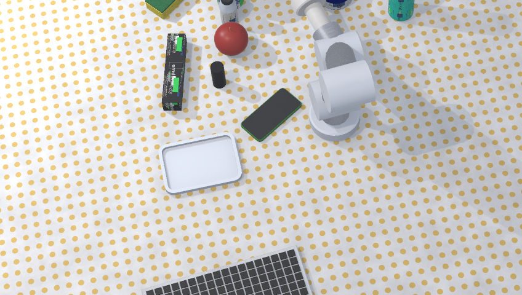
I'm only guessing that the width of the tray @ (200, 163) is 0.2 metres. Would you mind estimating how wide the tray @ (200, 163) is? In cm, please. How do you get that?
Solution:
Depth ≈ 292.0 cm
Opposite edges: (162, 171), (238, 155)
Size in pixels = sqrt((238 - 162)^2 + (171 - 155)^2) = 78 px
Focal length ≈ 1260 px
Actual size = depth * size in pixels / focal length = 292.0 * 78 / 1260 = 18.1 cm
